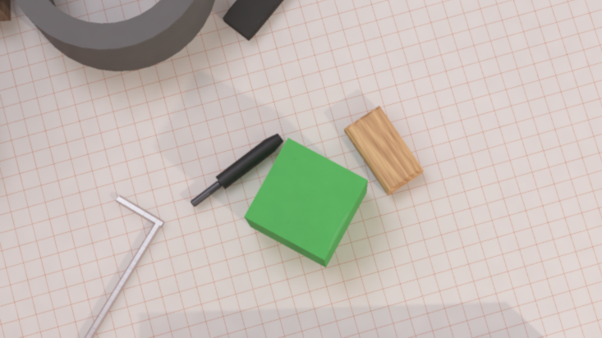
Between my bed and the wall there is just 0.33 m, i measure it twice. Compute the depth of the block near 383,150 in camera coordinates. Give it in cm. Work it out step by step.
Real size ≈ 2.2 cm
Opposite edges: (366, 162), (401, 138)
Size in the image = √((401 - 366)² + (162 - 138)²) = 42 px
Focal length ≈ 1360 px
Distance = focal length × real size / size in the image = 1360 × 2.2 / 42 = 71.2 cm
